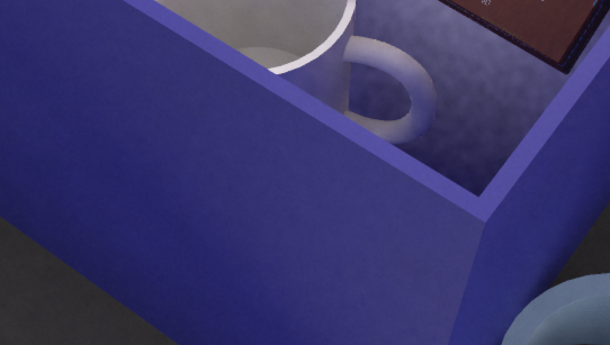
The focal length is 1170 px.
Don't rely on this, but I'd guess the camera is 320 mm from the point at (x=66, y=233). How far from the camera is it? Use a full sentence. The distance from the camera to the point at (x=66, y=233) is 439 mm.
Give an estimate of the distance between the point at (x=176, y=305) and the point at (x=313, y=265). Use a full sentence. Measured in 3D, the distance from the point at (x=176, y=305) to the point at (x=313, y=265) is 121 mm.
